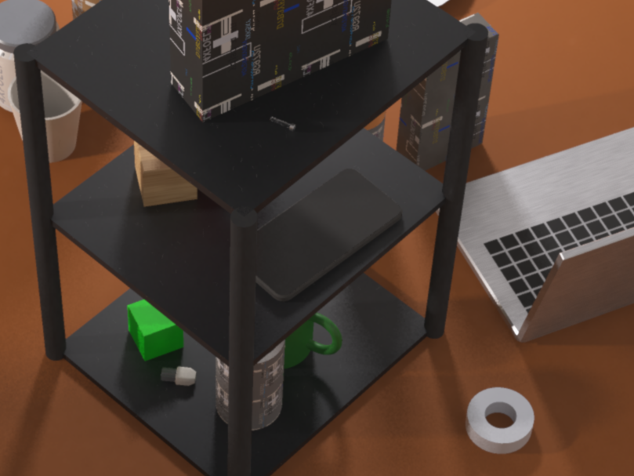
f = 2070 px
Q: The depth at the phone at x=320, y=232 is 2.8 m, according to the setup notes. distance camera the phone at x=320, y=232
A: 2.8 m
